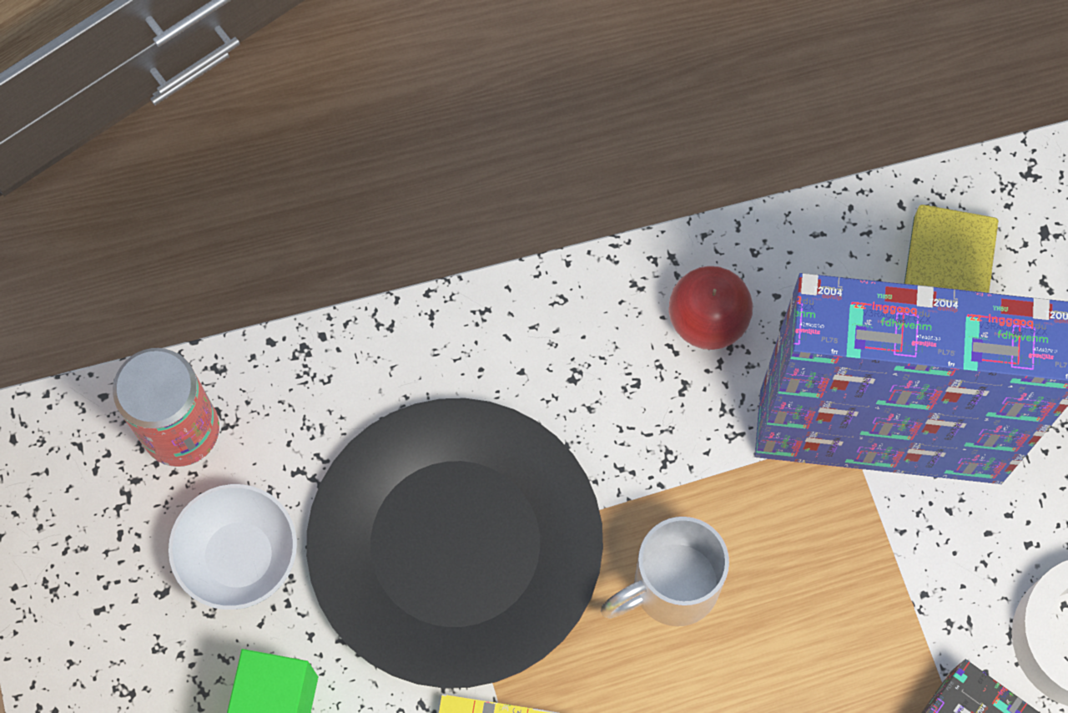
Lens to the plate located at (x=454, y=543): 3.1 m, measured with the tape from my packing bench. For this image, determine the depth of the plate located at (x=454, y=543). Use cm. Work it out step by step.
Depth = 310.0 cm (as stated)
No estimate is needed, so the answer is 310.0 cm.
